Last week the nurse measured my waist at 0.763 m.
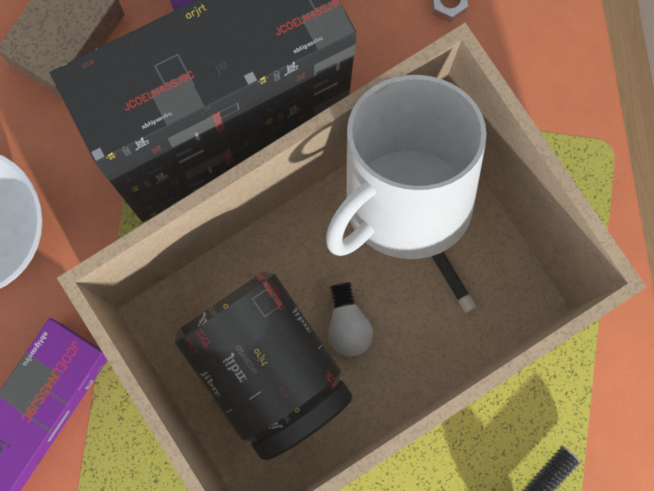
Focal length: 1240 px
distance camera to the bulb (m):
0.89
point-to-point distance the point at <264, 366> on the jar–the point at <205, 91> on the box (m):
0.181
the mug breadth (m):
0.083
